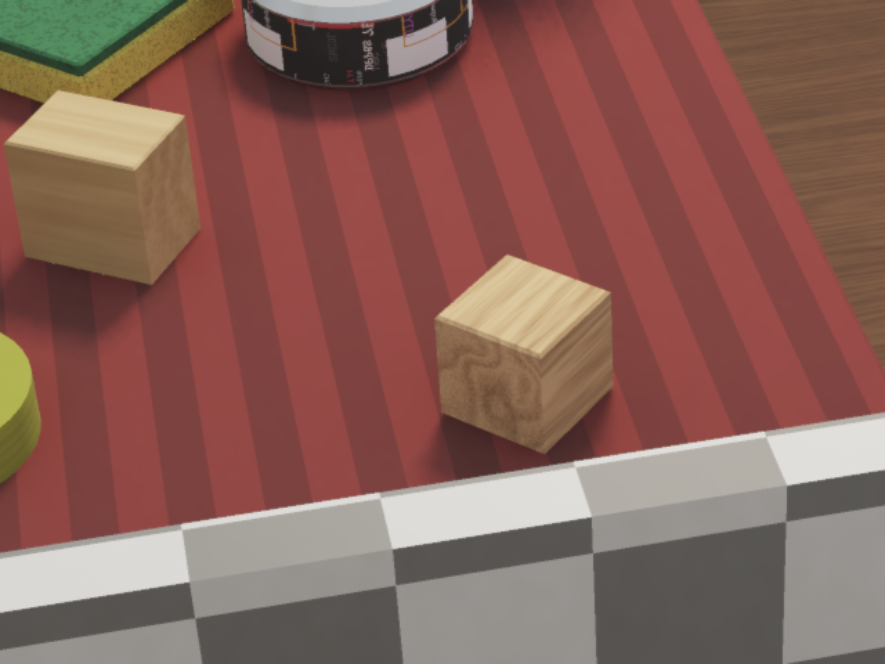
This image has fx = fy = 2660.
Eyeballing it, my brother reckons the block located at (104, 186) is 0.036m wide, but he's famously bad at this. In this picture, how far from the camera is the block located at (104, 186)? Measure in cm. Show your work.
Real size ≈ 6.3 cm
Edge pixels: (9, 168), (196, 205)
Size in the image = √((196 − 9)² + (205 − 168)²) = 191 px
Distance from the camera = focal length × real size ÷ size in the image = 2660 × 6.3 ÷ 191 = 87.7 cm
